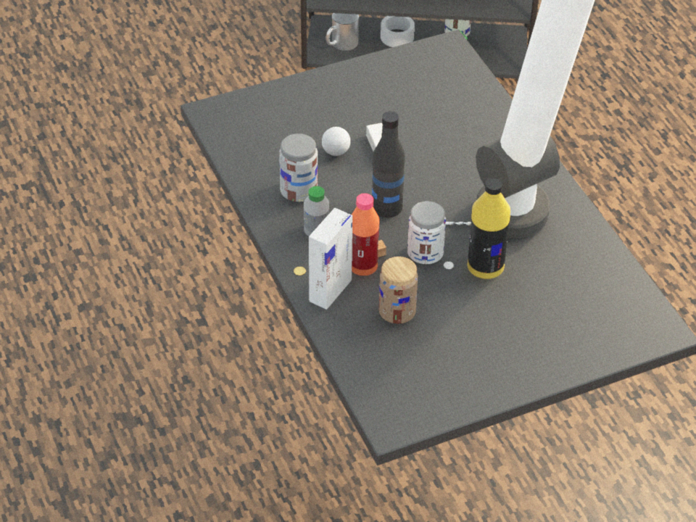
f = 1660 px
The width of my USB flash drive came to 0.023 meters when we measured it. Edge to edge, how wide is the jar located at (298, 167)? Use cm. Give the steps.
Depth ~ 316.3 cm
Edge pixels: (280, 167), (317, 167)
Apparent span = 317 - 280 = 37 px
Real span = depth * apparent span / focal length = 316.3 * 37 / 1660 = 7.1 cm
